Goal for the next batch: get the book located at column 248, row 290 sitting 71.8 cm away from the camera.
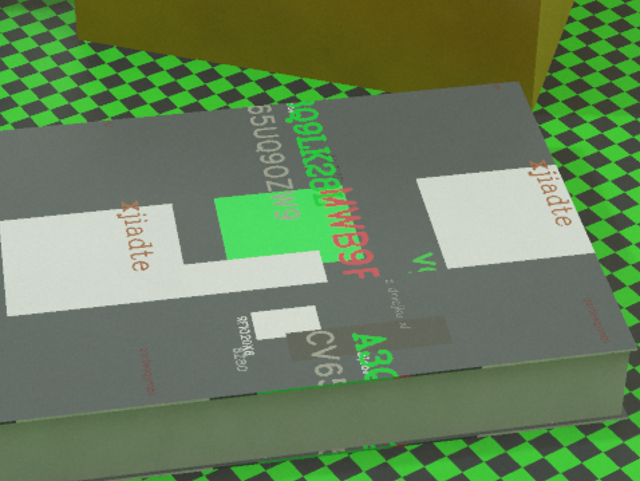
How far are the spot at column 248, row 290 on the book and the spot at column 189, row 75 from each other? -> around 18.6 cm
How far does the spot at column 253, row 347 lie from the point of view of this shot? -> around 65.7 cm
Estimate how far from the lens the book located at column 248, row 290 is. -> around 68 cm
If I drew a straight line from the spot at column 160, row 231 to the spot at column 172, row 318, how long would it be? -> around 4.8 cm
